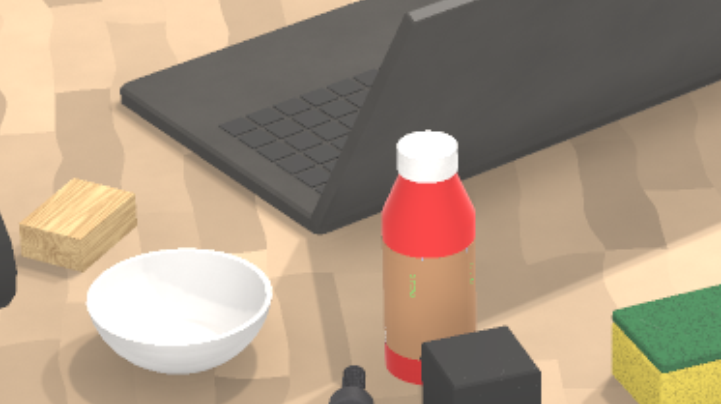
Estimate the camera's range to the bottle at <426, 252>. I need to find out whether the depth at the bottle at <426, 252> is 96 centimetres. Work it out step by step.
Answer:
Real span ≈ 10.7 cm
Endpoints: (428, 132), (428, 341)
Span in the image = 341 − 132 = 209 px
Focal length ≈ 3430 px
Distance = focal length × real span / span in the image = 3430 × 10.7 / 209 = 175.6 cm
